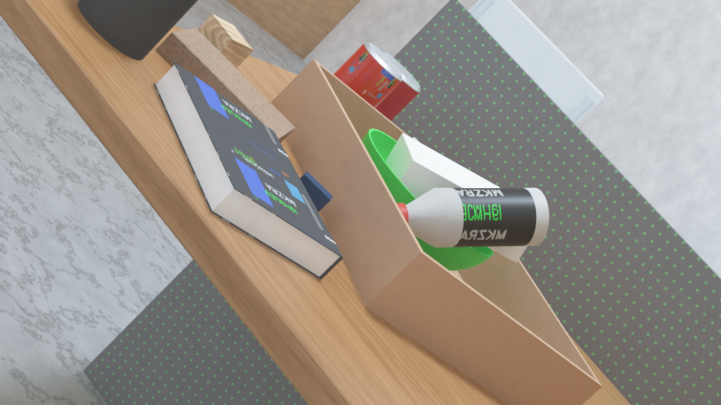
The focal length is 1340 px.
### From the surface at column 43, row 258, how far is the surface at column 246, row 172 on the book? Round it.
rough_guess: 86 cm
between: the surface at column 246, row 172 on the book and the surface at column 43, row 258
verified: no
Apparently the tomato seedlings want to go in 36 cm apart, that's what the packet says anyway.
131 cm.

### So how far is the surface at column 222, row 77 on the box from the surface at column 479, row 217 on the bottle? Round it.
30 cm.

